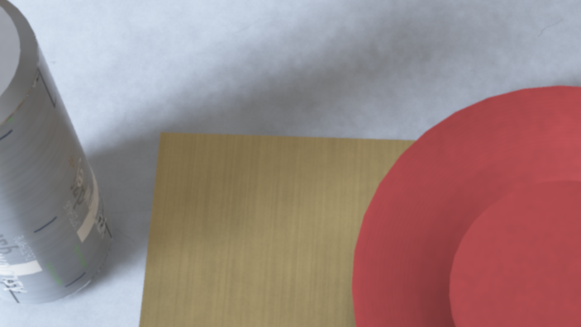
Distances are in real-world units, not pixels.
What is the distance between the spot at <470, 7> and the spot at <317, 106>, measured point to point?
7.7 centimetres.
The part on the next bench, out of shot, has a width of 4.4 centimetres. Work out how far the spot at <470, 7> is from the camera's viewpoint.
53.5 centimetres.
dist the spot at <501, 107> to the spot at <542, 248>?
5.7 centimetres.
